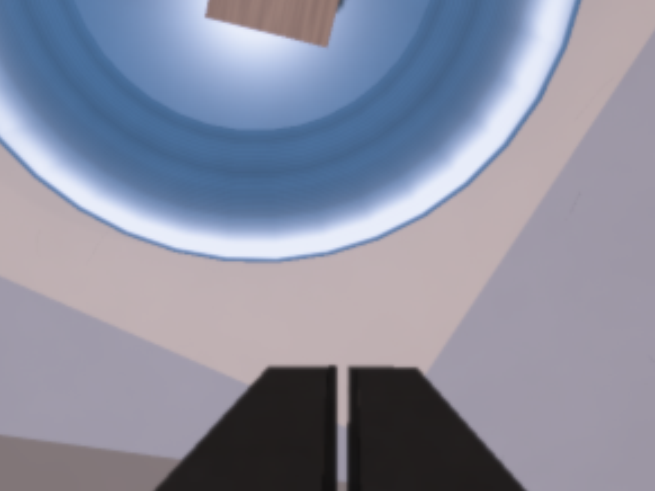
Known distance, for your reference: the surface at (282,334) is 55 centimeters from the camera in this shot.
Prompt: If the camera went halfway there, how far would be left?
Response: It works out to 27.5 centimeters.

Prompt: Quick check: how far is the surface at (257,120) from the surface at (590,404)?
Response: Straight line: 26.8 centimeters.

